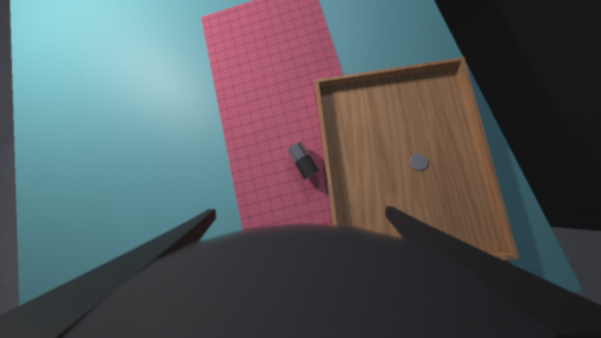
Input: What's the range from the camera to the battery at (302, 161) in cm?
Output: 29.8cm
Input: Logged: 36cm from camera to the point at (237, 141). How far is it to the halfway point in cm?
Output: 18cm
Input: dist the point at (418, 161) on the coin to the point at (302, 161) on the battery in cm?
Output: 17.4cm
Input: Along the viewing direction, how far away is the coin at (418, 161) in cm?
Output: 32cm
